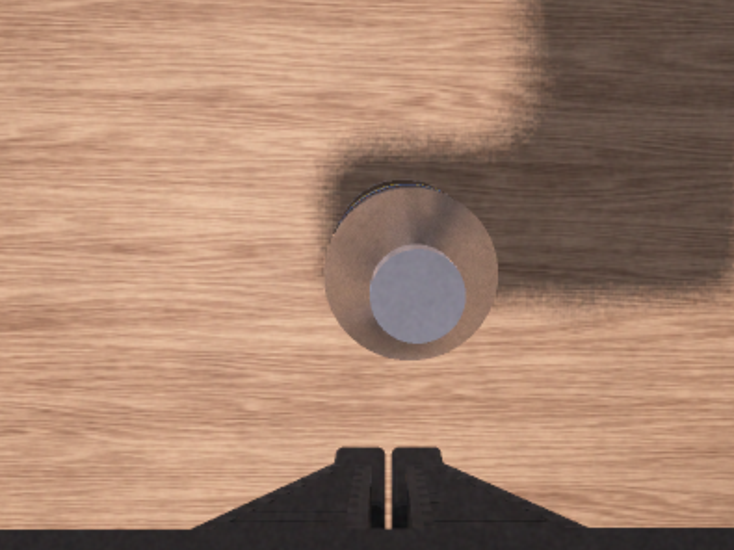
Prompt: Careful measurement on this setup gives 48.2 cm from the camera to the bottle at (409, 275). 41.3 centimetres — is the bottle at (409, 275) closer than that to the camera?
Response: no

